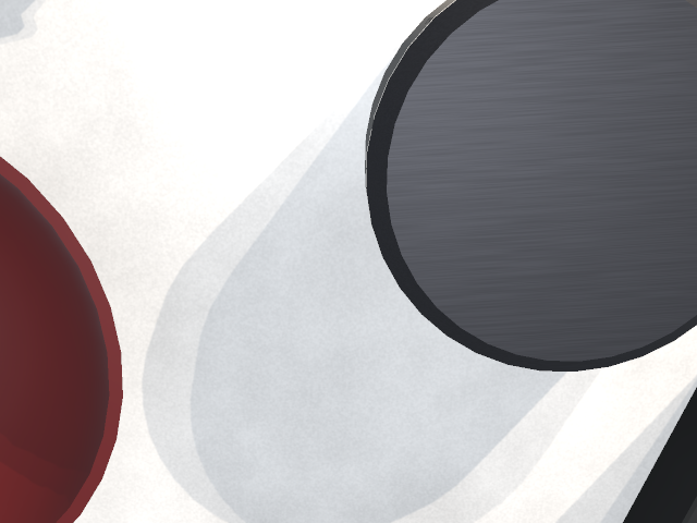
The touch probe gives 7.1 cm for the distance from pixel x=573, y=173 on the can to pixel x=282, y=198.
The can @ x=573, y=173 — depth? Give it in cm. 17.2 cm
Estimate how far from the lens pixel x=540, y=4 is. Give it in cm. 16.3 cm
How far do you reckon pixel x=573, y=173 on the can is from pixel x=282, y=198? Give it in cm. 7.1 cm
